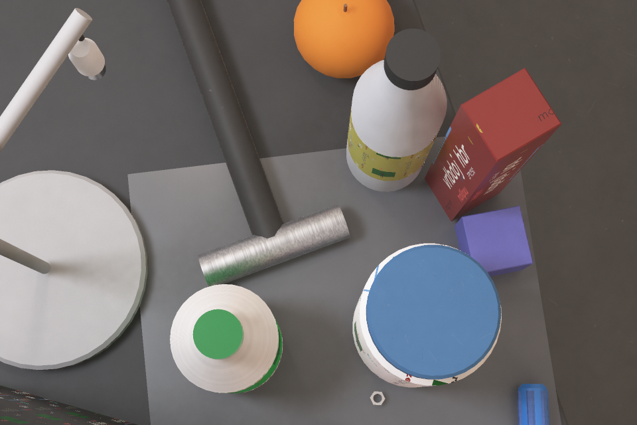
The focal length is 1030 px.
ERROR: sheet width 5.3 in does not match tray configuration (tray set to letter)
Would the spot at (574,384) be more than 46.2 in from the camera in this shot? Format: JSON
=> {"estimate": true}
